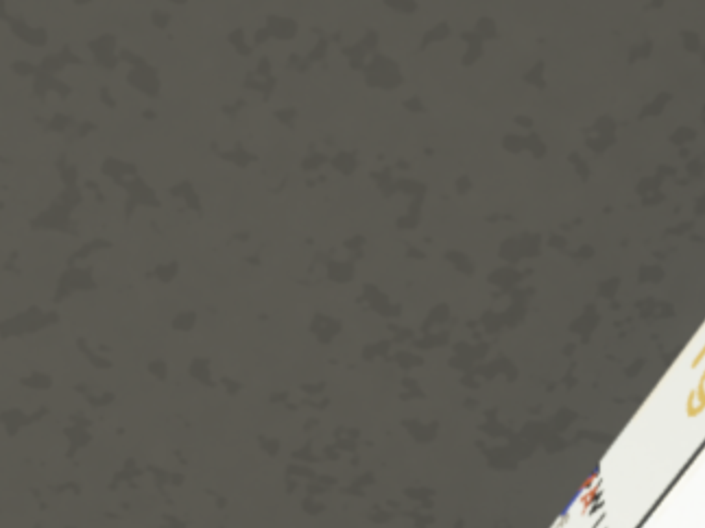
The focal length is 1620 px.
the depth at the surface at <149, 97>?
14.8 cm
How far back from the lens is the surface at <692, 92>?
14.5 cm
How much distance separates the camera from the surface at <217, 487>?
17.4 cm
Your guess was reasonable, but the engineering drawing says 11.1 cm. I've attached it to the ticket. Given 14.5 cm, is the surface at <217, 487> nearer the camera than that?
Yep
